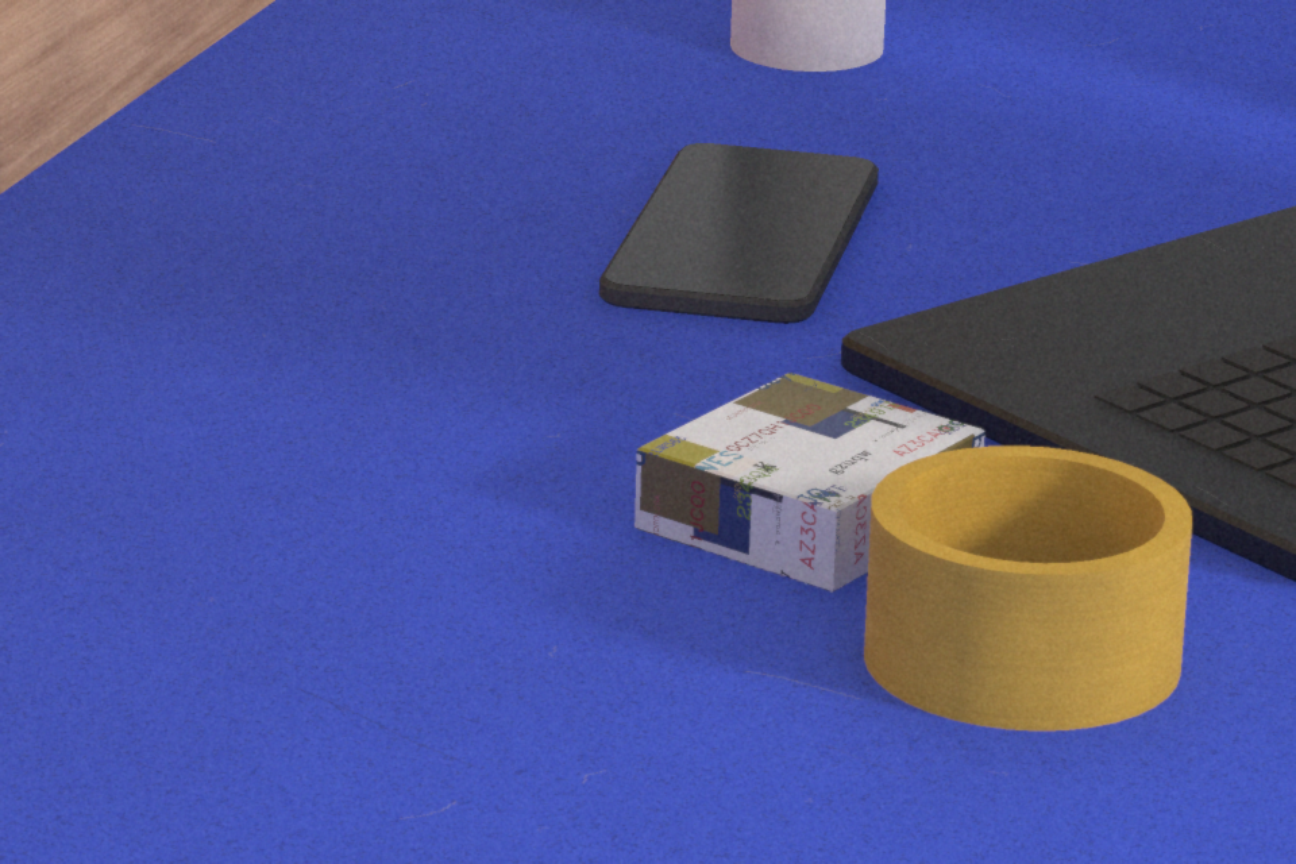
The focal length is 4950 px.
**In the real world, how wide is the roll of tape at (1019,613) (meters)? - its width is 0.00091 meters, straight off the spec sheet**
0.00091 meters can't be right. It looks like about 0.09 meters.

